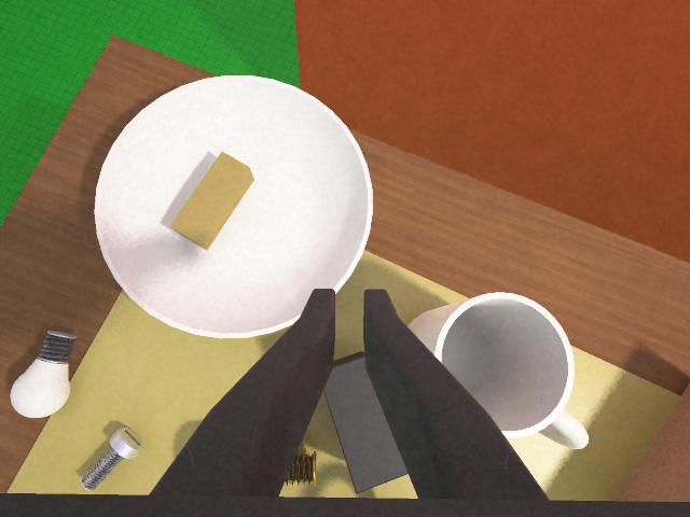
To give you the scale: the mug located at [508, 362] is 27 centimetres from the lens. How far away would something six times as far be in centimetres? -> That would be 162 centimetres.
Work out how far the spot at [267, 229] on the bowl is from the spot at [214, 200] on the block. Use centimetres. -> The distance from the spot at [267, 229] on the bowl to the spot at [214, 200] on the block is 4.1 centimetres.
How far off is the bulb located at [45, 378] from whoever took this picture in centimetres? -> Relative to the camera, the bulb located at [45, 378] sits at a depth of 26 centimetres.
